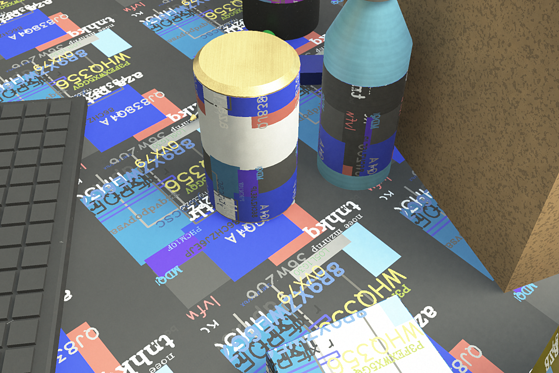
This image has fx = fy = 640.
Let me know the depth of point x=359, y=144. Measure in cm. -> 45cm
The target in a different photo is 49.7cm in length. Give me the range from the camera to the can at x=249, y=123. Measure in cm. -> 38.9cm
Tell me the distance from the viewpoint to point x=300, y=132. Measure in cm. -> 52.9cm
